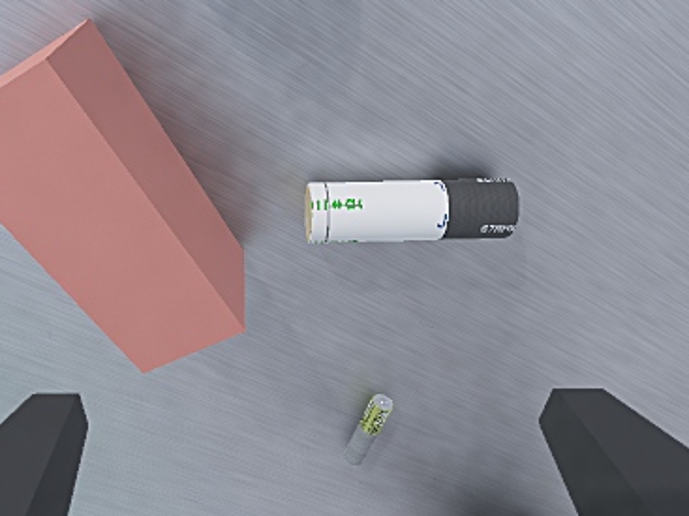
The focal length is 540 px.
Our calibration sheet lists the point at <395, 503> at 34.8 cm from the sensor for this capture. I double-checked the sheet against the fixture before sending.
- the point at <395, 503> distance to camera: 34.8 cm
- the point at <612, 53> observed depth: 20.5 cm
